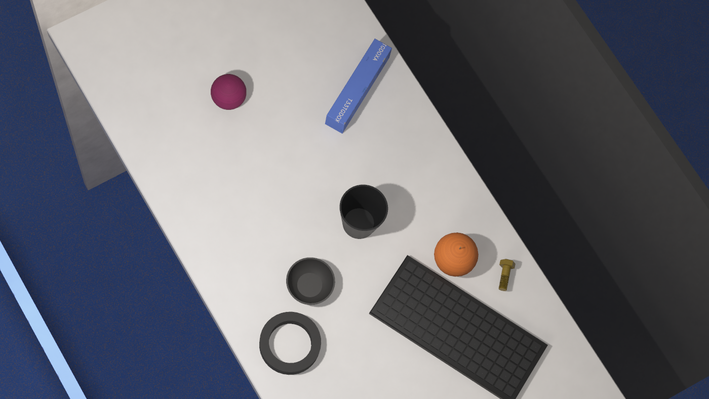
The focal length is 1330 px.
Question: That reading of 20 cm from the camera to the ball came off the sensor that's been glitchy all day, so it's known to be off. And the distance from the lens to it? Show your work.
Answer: Physical span ≈ 6.5 cm
Opposite edges: (210, 91), (246, 91)
Apparent span = 246 - 210 = 36 px
Depth = focal length · physical span / apparent span = 1330 · 6.5 / 36 = 240.1 cm
